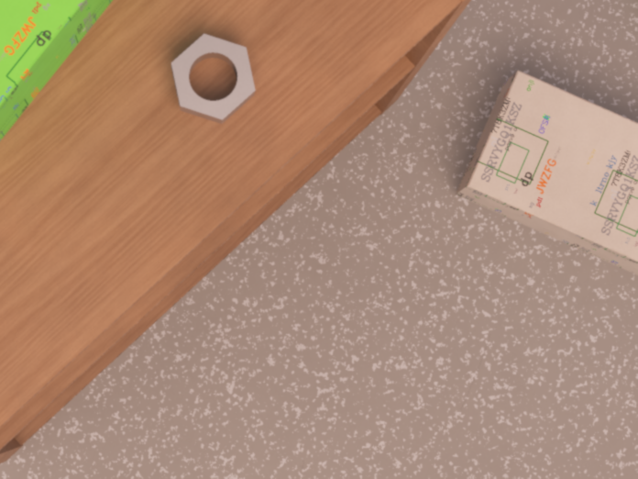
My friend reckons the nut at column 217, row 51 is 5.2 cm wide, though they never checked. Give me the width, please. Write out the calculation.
Depth ≈ 100.4 cm
Edges: (175, 86), (250, 71)
Size in pixels = √((250 − 175)² + (86 − 71)²) = 76 px
Focal length ≈ 2400 px
Physical size = depth × size in pixels ÷ focal length = 100.4 × 76 ÷ 2400 = 3.2 cm
